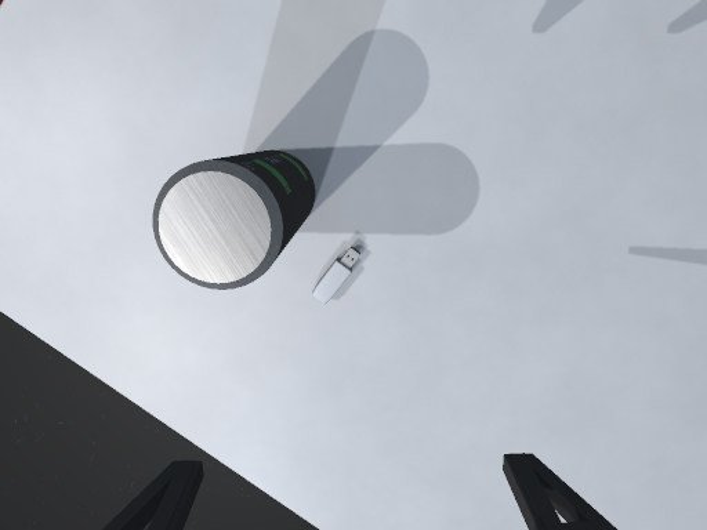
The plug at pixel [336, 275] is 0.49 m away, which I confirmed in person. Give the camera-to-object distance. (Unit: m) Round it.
0.49 m
